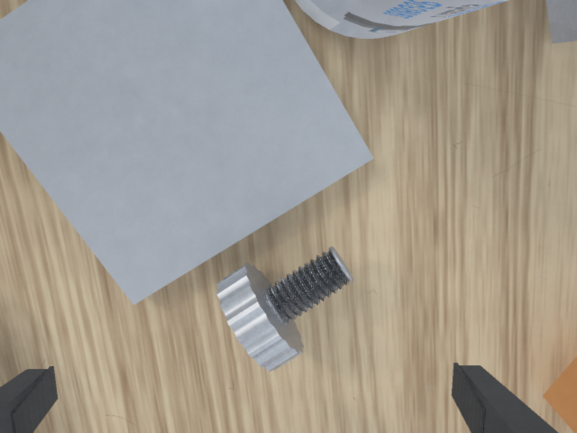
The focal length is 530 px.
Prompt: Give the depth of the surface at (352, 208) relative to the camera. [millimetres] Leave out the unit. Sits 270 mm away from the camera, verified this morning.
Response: 270

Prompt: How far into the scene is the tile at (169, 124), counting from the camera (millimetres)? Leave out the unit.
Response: 242

